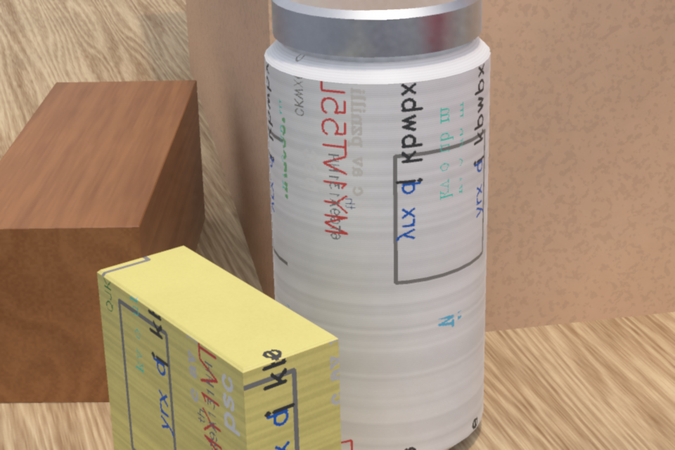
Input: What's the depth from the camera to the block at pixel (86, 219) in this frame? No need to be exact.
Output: 0.47 meters, roughly.
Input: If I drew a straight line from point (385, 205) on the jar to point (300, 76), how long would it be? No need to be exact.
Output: About 0.05 meters.
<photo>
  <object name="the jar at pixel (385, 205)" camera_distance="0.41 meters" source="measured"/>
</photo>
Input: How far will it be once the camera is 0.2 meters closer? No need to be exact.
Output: Going by the figure you gave, it's 0.21 meters.
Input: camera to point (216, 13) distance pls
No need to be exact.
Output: 0.67 meters from the camera.
